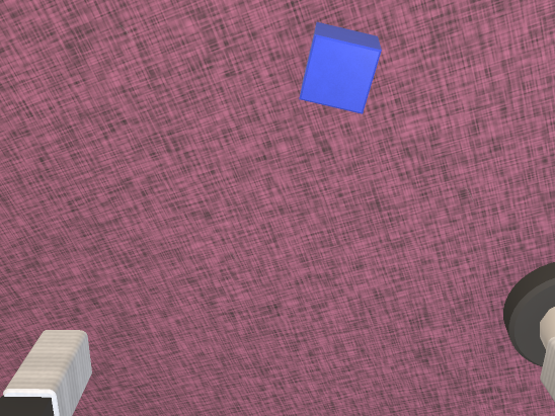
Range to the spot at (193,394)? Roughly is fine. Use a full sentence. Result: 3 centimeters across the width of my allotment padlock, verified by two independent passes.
The camera is separated from the spot at (193,394) by 51 centimeters.
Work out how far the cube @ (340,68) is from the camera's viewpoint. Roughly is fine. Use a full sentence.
The z-distance from the camera to the cube @ (340,68) is 33 centimeters.
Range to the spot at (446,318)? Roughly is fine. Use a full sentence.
Seen from the camera, the spot at (446,318) lies at a depth of 45 centimeters.
